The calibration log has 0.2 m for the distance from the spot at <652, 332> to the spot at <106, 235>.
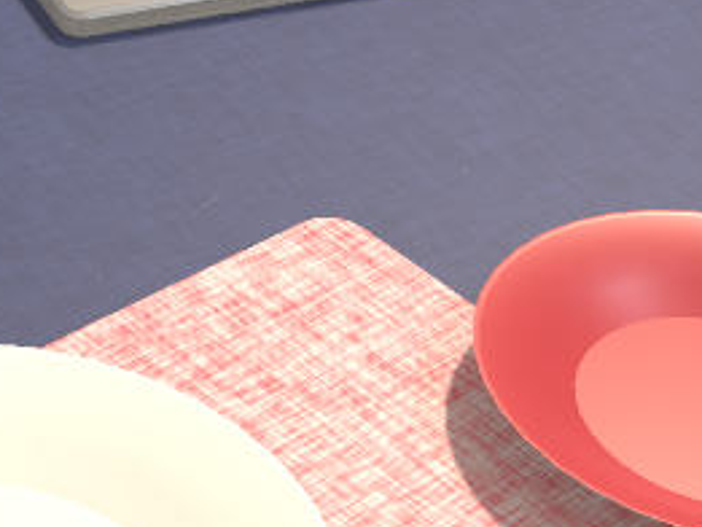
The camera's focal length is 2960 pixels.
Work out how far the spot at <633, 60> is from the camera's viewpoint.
about 1.22 m

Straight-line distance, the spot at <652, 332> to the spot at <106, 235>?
0.2 m

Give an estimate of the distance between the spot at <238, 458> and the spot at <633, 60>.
about 0.34 m

